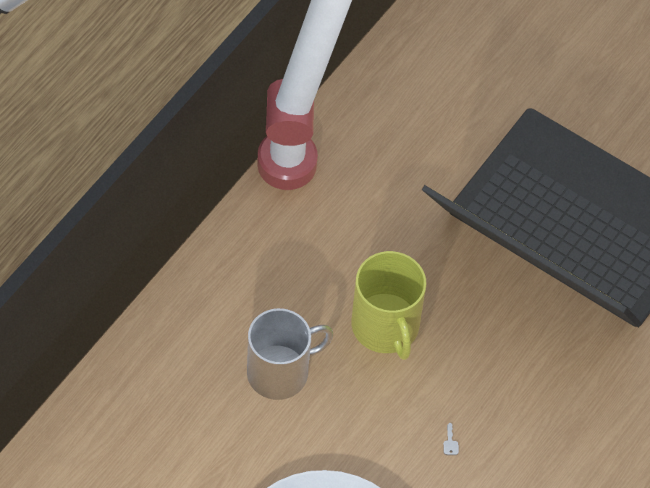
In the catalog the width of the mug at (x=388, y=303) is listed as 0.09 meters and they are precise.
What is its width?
0.09 meters
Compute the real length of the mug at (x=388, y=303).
0.14 meters
